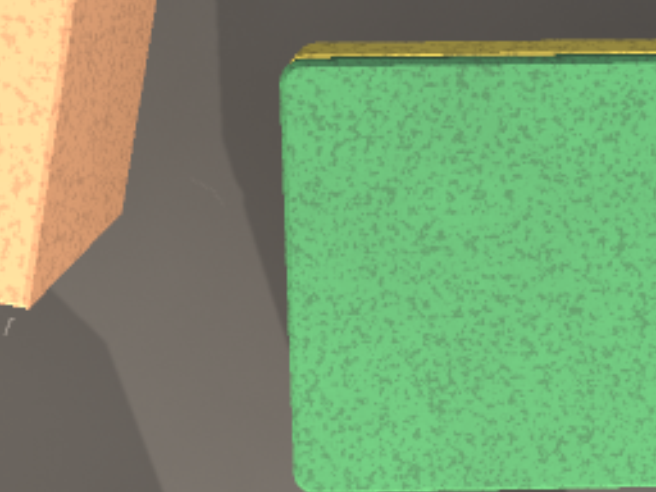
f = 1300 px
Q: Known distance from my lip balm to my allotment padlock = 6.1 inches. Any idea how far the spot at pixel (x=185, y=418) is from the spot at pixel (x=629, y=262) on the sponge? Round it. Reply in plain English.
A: I get 4 inches.
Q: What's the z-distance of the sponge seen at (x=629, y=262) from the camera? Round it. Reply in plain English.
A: 8 inches or so.
